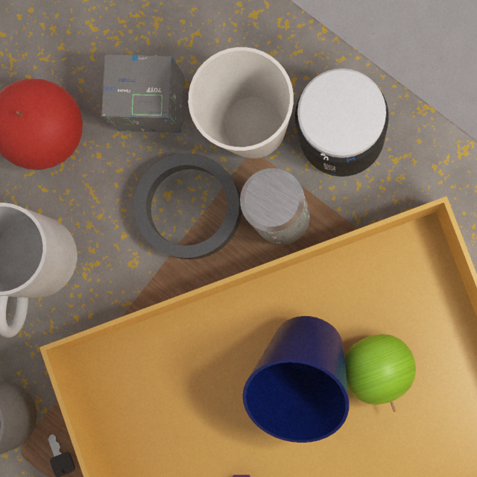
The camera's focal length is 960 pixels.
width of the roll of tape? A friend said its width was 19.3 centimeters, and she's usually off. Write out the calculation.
Depth ≈ 89.7 cm
Edges: (149, 168), (225, 244)
Size in pixels = √((225 − 149)² + (244 − 168)²) = 107 px
Actual size = depth × size in pixels ÷ focal length = 89.7 × 107 ÷ 960 = 10.0 cm
